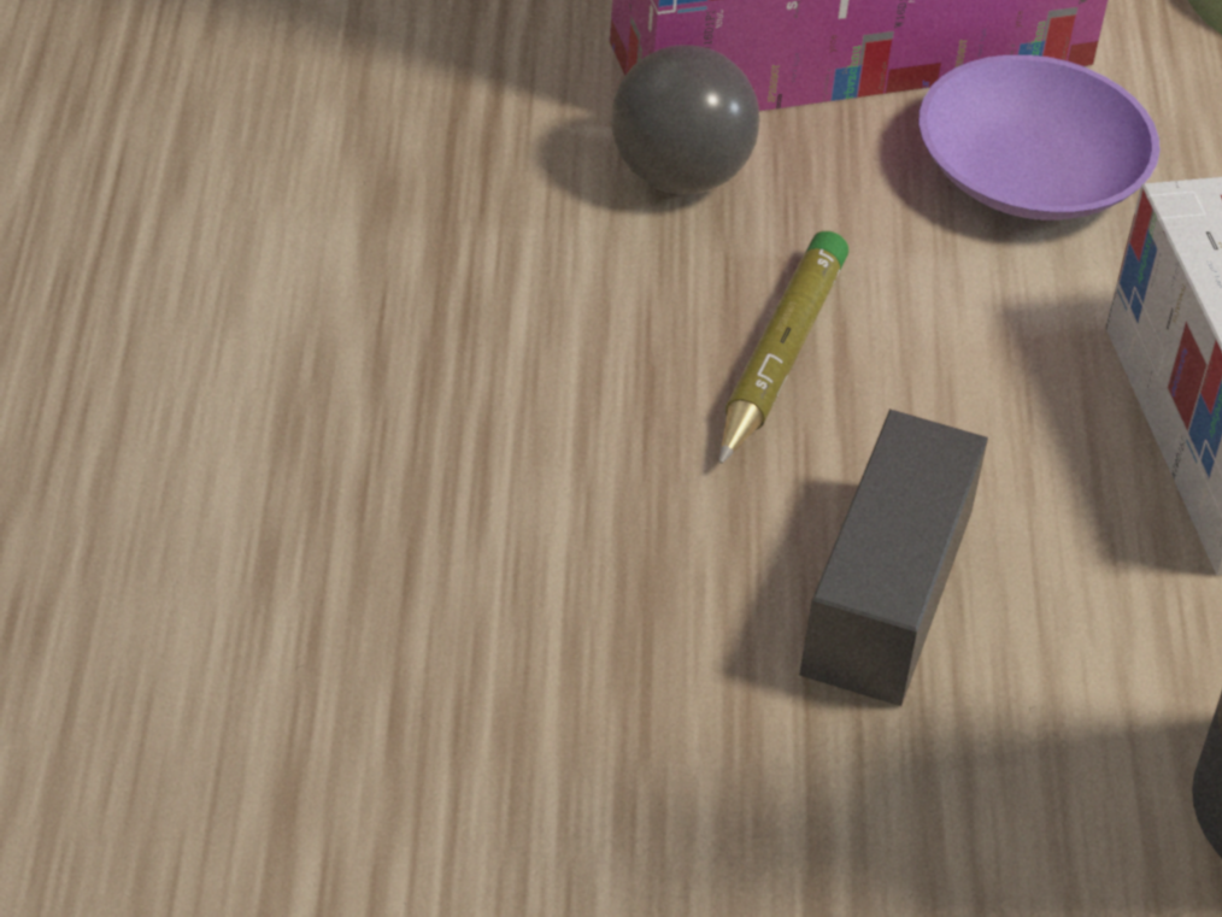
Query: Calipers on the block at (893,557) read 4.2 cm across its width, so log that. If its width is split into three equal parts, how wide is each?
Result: 1.4 cm
